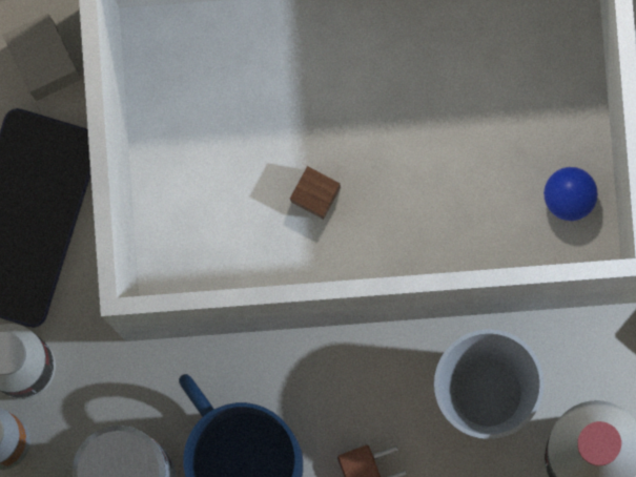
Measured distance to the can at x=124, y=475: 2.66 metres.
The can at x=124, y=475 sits 2.66 metres from the camera.
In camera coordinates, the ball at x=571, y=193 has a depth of 2.74 metres.
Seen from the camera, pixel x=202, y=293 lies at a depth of 2.58 metres.
